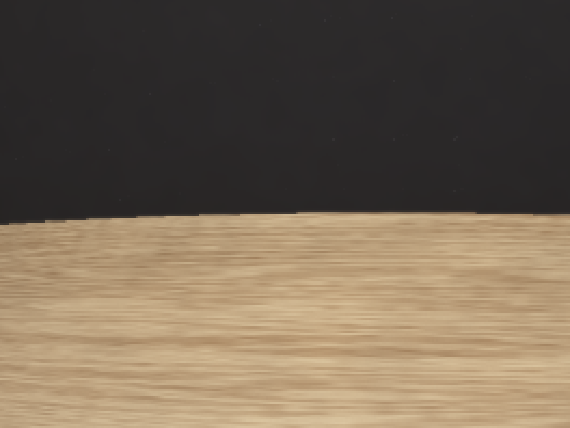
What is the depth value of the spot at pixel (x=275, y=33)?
64.7 centimeters

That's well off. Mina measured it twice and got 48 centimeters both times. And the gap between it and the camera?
48 centimeters

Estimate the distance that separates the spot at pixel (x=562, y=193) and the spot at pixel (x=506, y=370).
33.3 centimeters

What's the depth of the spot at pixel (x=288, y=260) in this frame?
29.4 centimeters

